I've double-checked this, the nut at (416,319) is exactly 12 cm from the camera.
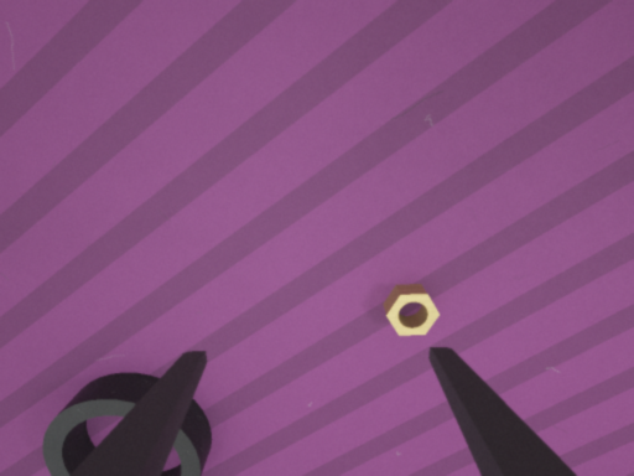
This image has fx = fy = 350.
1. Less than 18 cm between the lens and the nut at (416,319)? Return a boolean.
true
